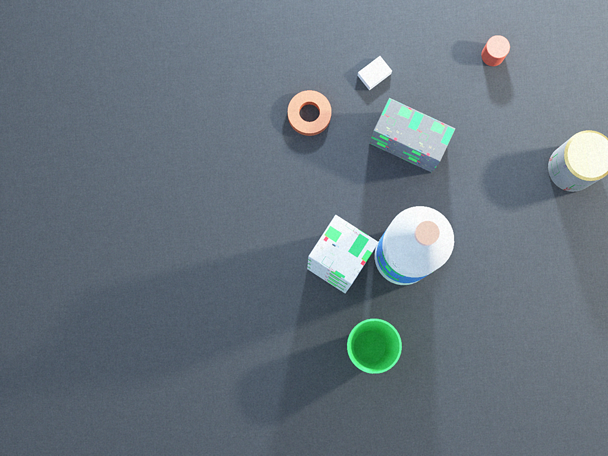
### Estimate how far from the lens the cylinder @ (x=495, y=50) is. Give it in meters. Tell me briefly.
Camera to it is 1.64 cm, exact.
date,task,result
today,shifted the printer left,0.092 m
About 1.64 m, going by the photo. Is 1.64 cm a typo?

